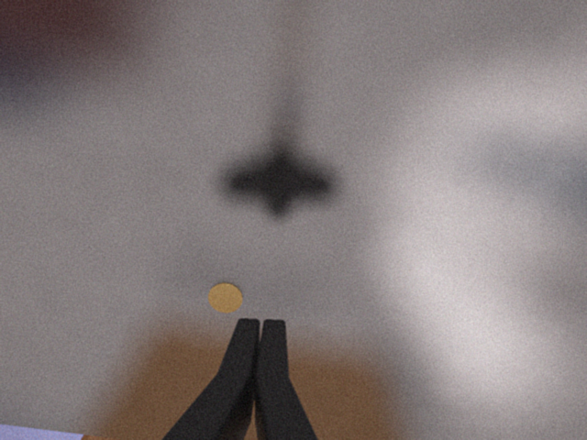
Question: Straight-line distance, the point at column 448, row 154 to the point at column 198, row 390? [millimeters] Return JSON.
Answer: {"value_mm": 244}

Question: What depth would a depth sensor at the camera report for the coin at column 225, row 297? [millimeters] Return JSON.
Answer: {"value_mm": 214}

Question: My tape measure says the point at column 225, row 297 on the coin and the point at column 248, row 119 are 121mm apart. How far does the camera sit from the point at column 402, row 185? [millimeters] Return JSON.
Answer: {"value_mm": 197}

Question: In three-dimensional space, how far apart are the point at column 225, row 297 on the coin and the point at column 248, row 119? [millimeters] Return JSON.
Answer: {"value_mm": 121}

